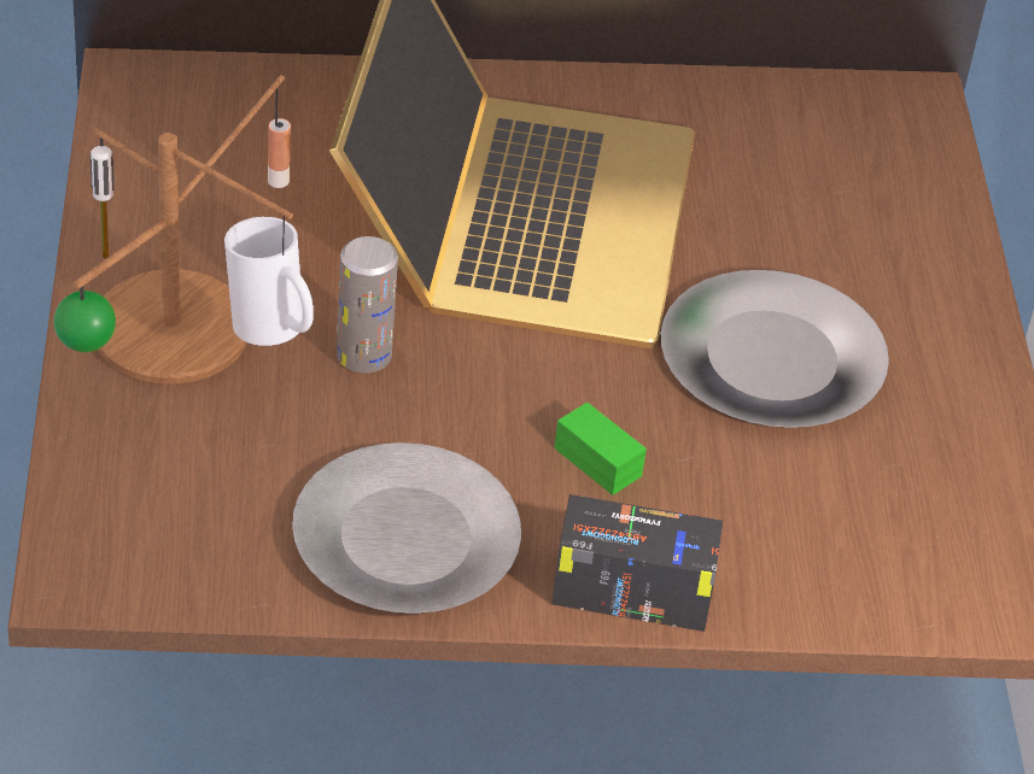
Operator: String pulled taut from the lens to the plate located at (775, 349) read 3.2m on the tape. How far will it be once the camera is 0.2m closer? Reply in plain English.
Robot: That would be 3m.
